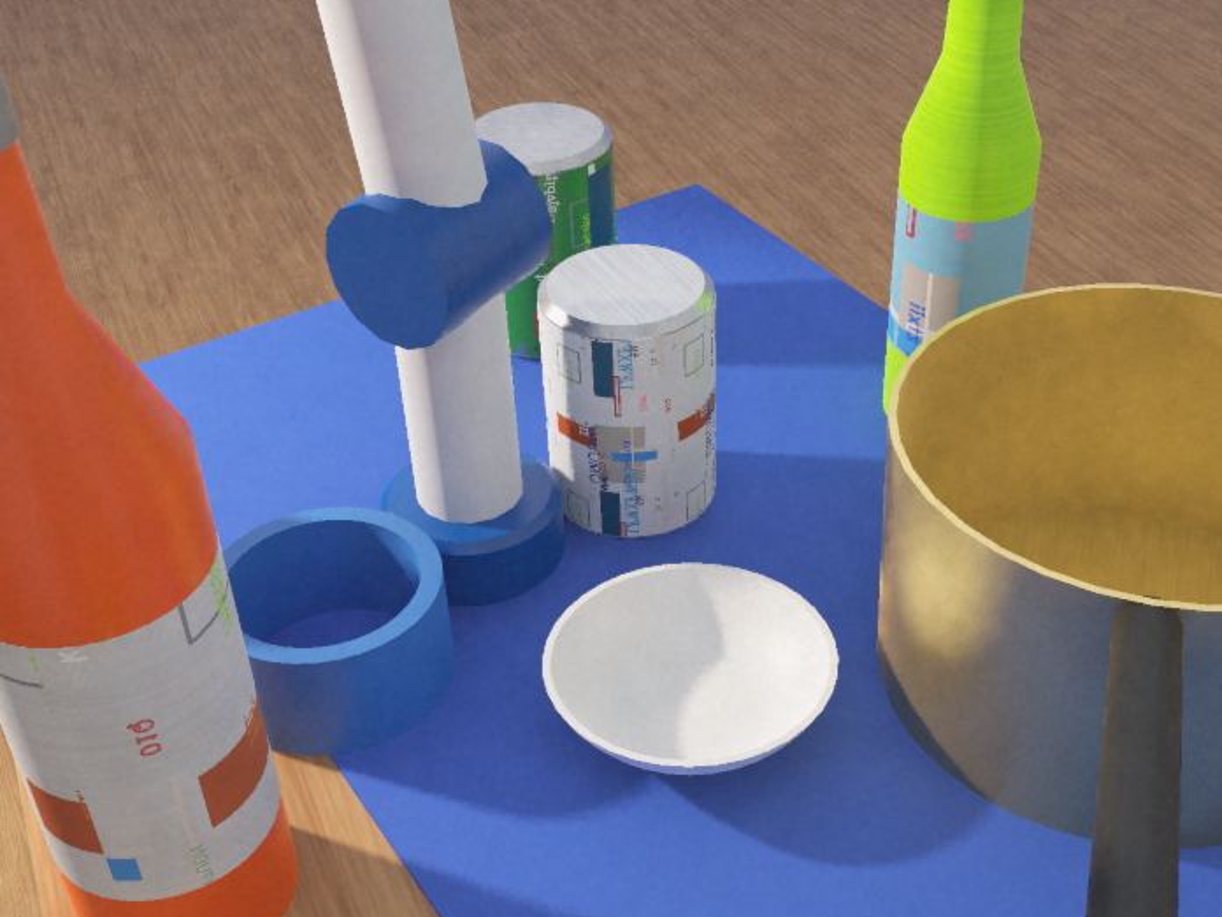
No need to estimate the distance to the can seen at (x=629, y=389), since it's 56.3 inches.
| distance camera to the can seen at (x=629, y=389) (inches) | 56.3 |
